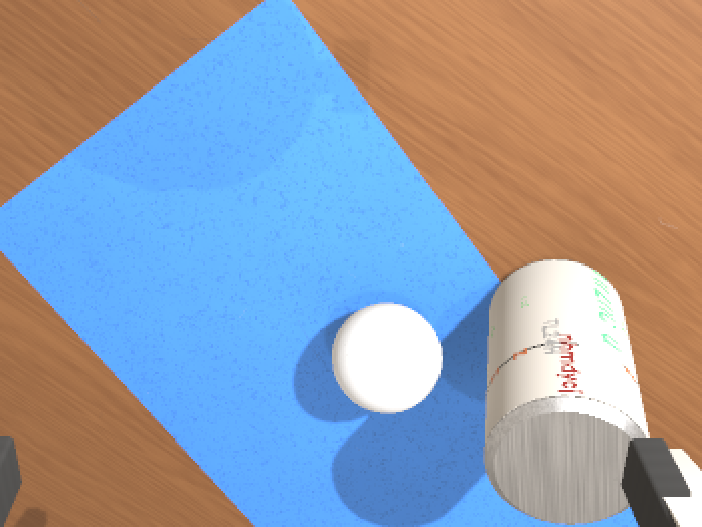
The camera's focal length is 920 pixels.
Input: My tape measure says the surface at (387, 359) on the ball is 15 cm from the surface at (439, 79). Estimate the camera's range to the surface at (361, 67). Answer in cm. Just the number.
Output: 47.9
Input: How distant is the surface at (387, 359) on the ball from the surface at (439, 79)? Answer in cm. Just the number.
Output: 15
